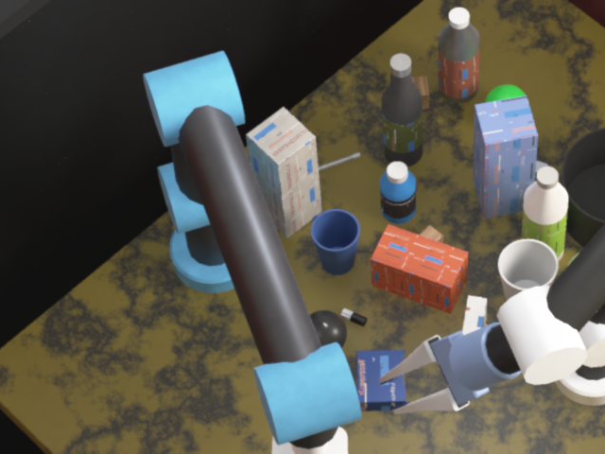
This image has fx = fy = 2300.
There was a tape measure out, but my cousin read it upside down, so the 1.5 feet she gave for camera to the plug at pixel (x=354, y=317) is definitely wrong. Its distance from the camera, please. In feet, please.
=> 10.8
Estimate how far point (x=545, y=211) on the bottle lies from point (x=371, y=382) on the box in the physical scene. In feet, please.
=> 1.1
